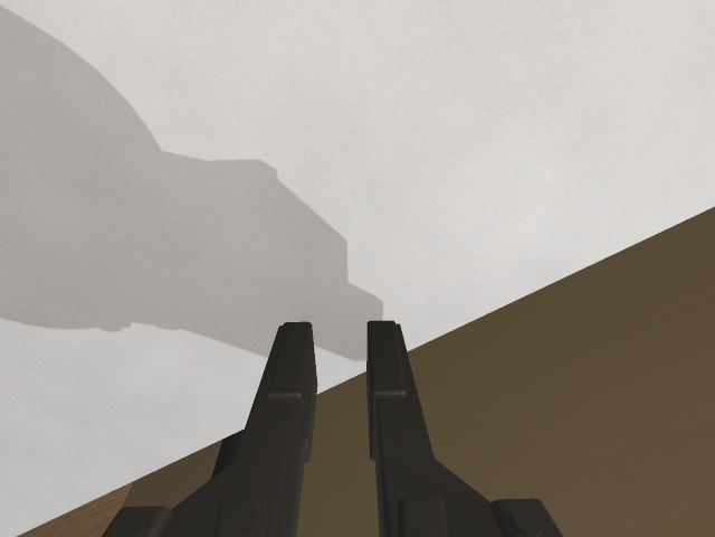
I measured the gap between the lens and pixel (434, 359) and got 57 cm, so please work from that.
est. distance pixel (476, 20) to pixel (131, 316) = 10.3 cm.
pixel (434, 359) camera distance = 57 cm.
